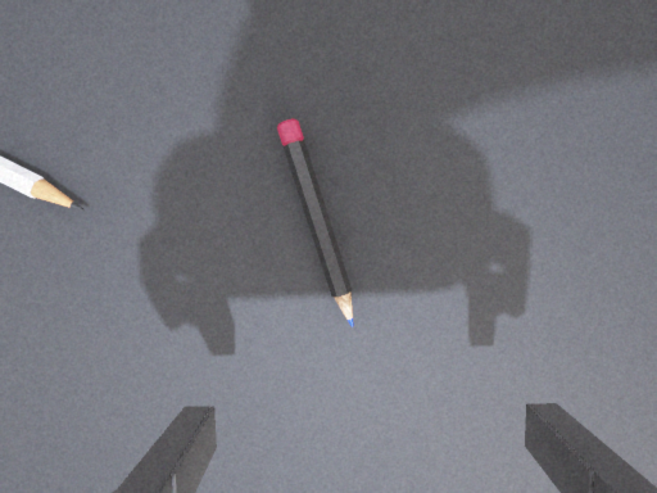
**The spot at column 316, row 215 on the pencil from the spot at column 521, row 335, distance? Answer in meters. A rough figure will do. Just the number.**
0.11

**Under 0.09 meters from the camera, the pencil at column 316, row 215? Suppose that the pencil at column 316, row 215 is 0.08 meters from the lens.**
yes

